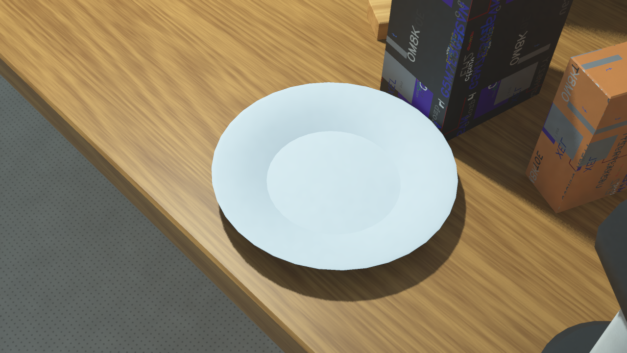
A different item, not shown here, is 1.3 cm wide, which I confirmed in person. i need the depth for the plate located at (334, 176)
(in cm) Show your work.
Real span ≈ 14.6 cm
Opposite edges: (211, 169), (457, 183)
Apparent span = √((457 − 211)² + (183 − 169)²) = 246 px
Focal length ≈ 720 px
Distance from the camera = focal length × real span / apparent span = 720 × 14.6 / 246 = 42.7 cm
